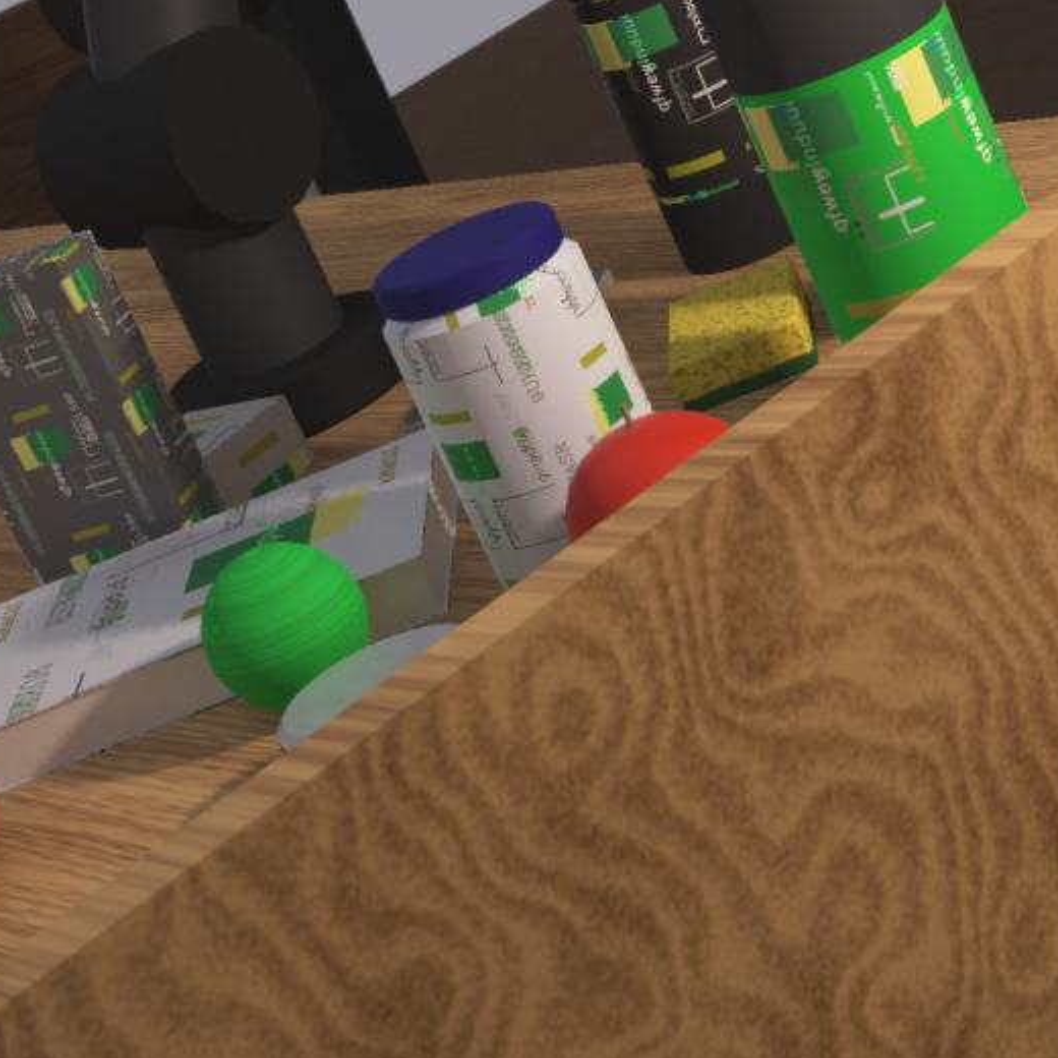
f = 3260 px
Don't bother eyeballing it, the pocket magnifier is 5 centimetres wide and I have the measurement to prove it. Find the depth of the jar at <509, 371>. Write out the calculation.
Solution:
Real span ~ 8.2 cm
Opposite edges: (430, 430), (620, 341)
Apparent span = sqrt((620 - 430)**2 + (430 - 341)**2) = 210 px
Distance = focal length * real span / apparent span = 3260 * 8.2 / 210 = 127.3 cm
